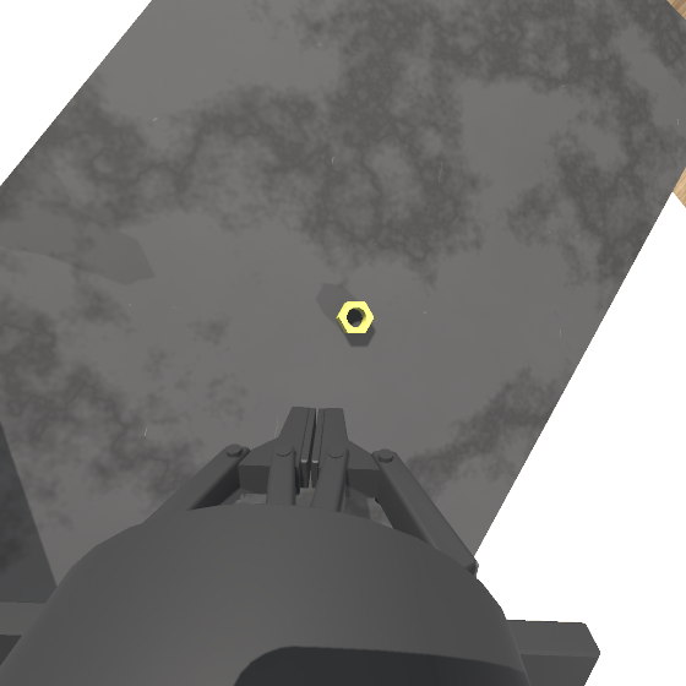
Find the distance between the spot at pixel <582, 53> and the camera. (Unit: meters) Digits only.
0.237
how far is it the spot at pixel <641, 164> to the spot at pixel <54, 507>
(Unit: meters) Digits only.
0.384
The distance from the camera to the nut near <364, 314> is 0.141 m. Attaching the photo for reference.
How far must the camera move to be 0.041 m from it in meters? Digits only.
0.1
